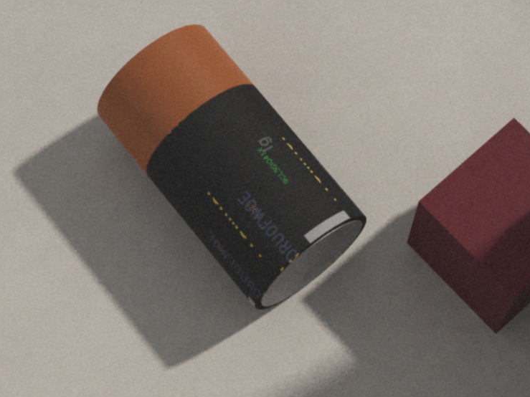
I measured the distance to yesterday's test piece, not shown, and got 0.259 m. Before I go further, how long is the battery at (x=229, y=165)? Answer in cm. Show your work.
Depth ≈ 42.1 cm
Endpoints: (136, 53), (320, 274)
Apparent span = √((320 − 136)² + (274 − 53)²) = 288 px
Focal length ≈ 1810 px
Actual span = depth × apparent span / focal length = 42.1 × 288 / 1810 = 6.7 cm
